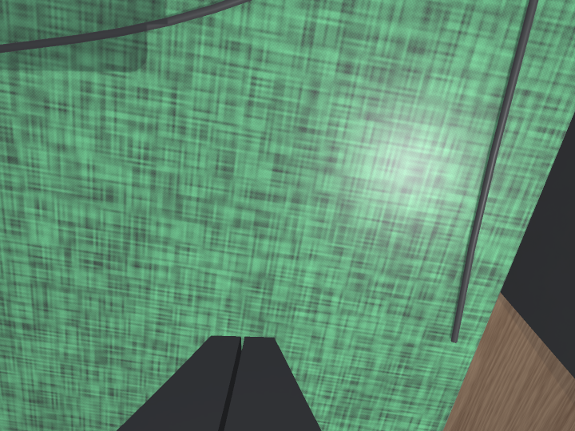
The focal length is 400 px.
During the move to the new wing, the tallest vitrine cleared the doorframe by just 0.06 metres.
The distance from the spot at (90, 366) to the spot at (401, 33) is 0.31 metres.
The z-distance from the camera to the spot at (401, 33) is 0.21 metres.
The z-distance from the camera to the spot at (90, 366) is 0.3 metres.
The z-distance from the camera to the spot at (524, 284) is 0.74 metres.
